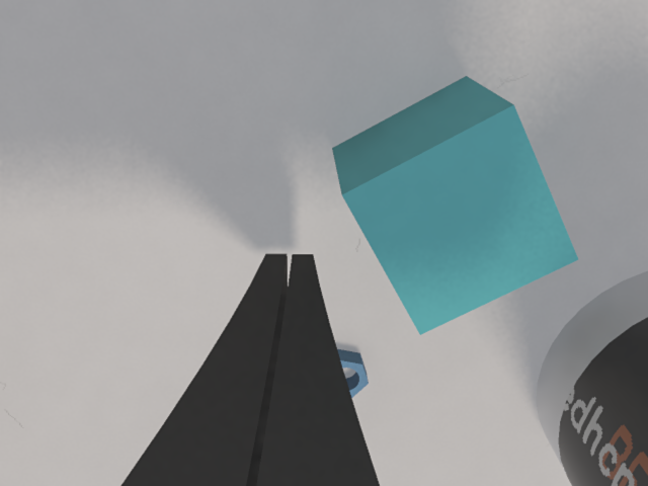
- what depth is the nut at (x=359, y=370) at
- About 148 mm from the camera.
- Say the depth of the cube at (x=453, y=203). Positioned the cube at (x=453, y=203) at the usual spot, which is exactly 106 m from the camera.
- 106 m can't be right. It looks like about 106 mm.
